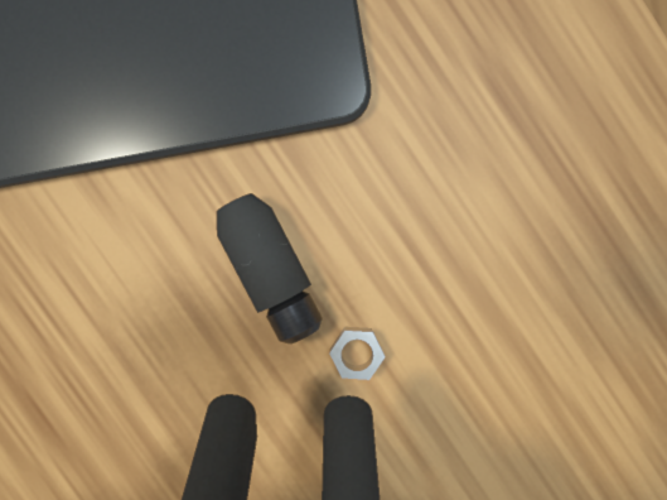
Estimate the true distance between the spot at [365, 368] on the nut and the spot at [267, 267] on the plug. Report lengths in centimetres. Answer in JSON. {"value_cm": 4.8}
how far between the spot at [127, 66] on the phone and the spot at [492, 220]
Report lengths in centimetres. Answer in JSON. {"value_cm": 13.1}
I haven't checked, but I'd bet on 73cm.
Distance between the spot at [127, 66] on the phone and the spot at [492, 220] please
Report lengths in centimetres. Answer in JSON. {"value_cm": 13.1}
